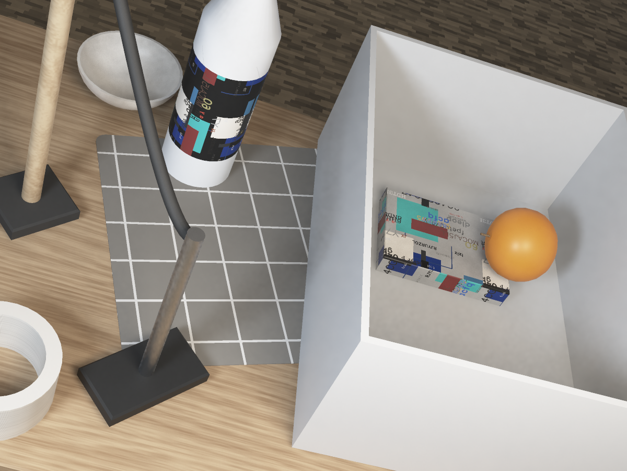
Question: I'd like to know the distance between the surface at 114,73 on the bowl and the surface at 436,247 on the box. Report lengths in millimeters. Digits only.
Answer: 403

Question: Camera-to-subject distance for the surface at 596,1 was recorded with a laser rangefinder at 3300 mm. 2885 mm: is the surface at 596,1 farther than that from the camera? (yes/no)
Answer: Yes.

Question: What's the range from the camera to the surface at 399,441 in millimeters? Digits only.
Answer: 820

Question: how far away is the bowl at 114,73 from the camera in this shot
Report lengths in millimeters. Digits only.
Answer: 1066

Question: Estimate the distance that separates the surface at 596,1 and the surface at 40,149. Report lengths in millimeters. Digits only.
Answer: 2841

